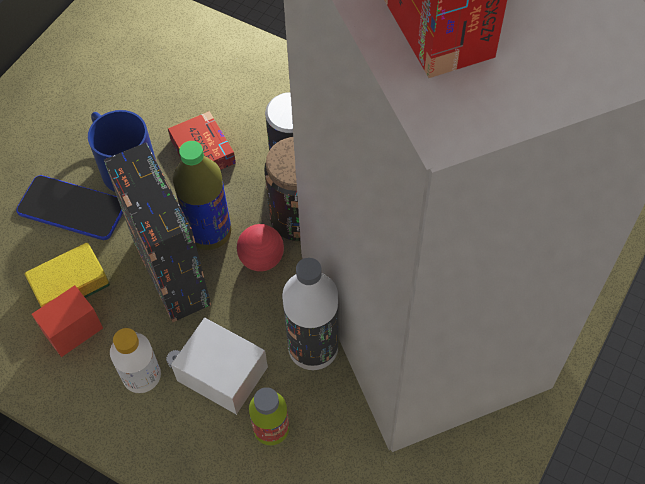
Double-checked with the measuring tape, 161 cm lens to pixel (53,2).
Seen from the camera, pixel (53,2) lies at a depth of 161 cm.
